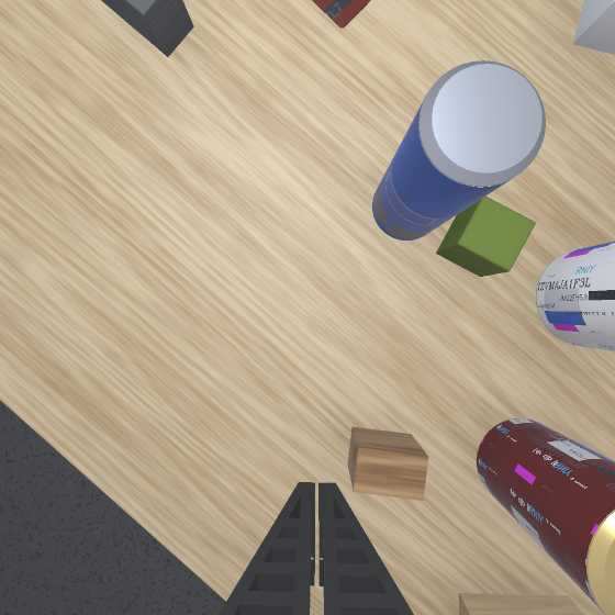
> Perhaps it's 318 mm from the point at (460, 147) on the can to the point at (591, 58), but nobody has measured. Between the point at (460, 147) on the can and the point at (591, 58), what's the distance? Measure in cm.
about 24 centimeters
